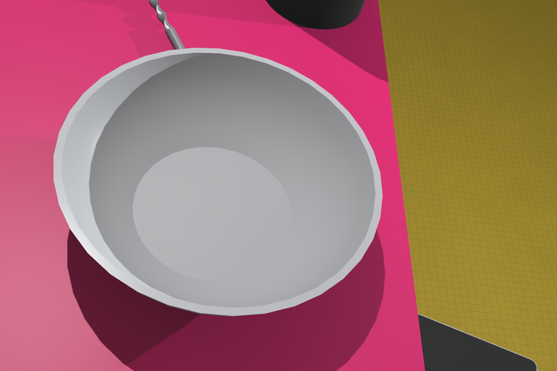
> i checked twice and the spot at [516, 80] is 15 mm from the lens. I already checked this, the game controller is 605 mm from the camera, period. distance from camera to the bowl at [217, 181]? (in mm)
311 mm.
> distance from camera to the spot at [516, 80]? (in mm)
About 1014 mm, going by the photo. Is 15 mm a typo?
